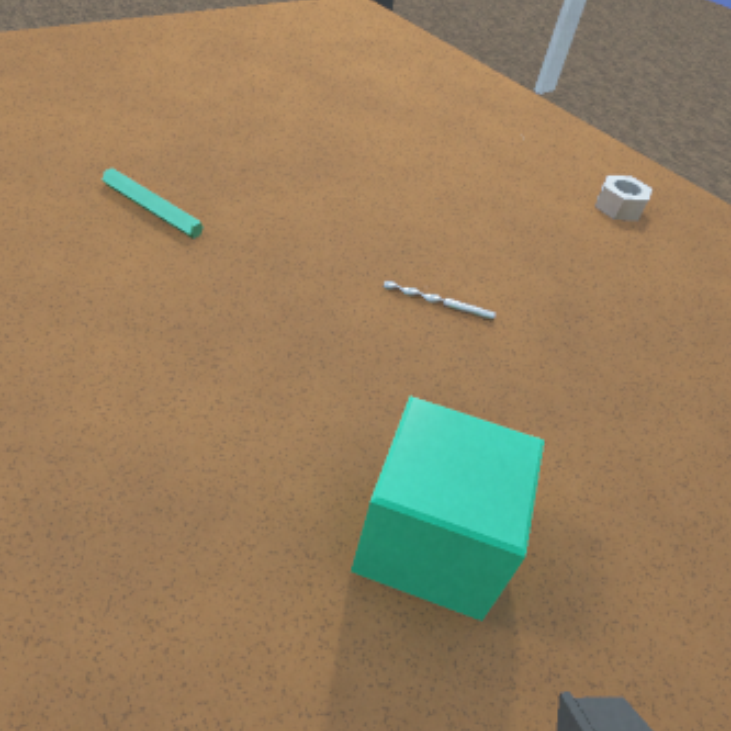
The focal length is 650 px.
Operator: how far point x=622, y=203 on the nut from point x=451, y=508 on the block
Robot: 27.2 cm
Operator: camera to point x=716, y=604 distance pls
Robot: 21.8 cm
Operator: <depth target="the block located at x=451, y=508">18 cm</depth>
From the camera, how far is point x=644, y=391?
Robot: 29.4 cm
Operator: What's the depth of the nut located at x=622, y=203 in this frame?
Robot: 39 cm
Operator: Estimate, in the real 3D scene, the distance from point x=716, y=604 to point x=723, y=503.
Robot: 4.6 cm
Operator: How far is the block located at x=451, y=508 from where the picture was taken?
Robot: 18 cm
